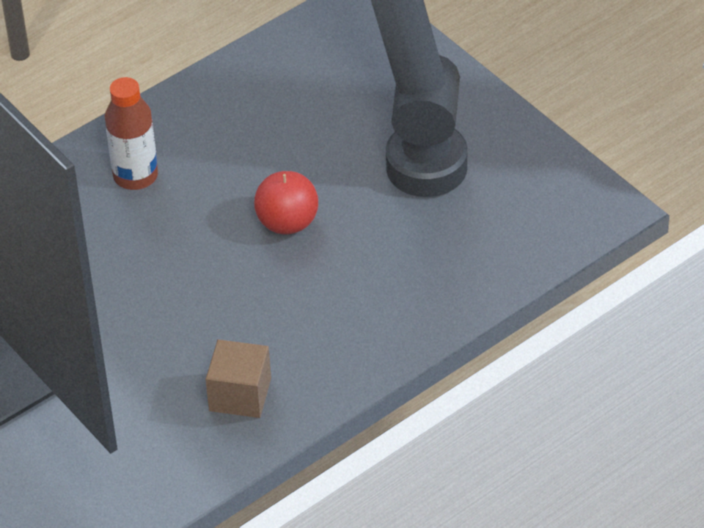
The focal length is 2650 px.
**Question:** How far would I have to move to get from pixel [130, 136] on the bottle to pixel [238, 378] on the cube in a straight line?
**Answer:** About 0.3 m apart.

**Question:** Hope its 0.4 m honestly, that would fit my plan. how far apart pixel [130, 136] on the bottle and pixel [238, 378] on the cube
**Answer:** roughly 0.3 m

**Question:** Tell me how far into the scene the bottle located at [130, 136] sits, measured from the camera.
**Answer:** Close to 2.7 m.

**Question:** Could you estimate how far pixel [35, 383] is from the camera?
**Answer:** The camera is 2.6 m from pixel [35, 383].

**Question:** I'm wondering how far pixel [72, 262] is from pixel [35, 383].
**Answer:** Somewhere around 0.4 m.

